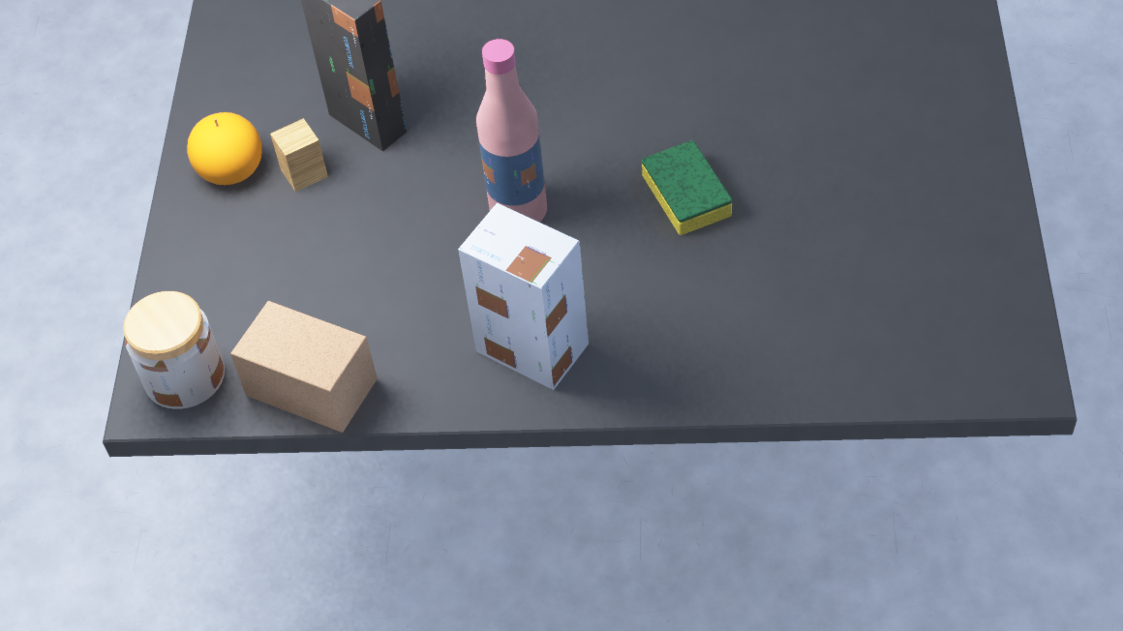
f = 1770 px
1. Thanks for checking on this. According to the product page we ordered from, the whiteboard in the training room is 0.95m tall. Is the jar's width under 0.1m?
yes
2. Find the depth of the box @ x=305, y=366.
1.64m or so.
